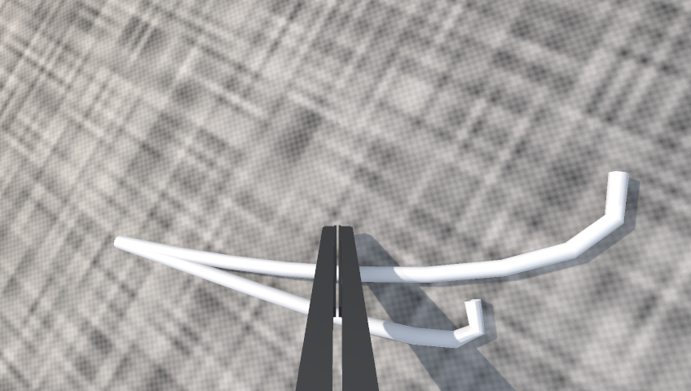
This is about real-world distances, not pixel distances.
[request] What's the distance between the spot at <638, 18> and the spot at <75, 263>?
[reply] around 21.7 cm
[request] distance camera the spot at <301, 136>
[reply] around 13.7 cm
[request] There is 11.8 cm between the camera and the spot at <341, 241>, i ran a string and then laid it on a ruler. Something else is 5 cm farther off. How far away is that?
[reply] 16.8 cm
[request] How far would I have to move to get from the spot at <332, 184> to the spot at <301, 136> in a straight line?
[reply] around 2.2 cm
